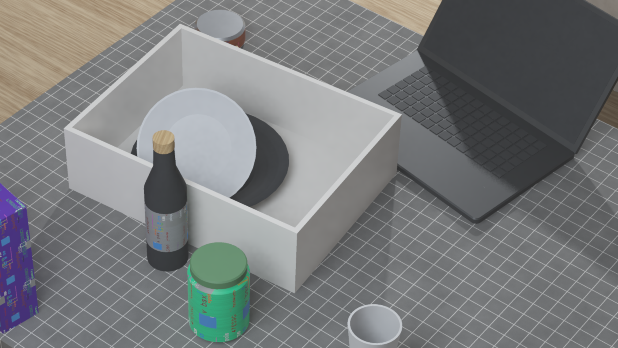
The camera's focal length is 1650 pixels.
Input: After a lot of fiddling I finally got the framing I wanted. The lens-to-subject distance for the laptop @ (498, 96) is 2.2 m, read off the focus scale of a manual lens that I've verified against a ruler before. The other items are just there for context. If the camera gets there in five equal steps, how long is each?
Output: 0.44 m
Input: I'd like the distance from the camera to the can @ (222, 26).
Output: 2.27 m
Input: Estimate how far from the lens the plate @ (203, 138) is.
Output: 2.04 m
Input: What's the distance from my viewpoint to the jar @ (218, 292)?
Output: 1.83 m
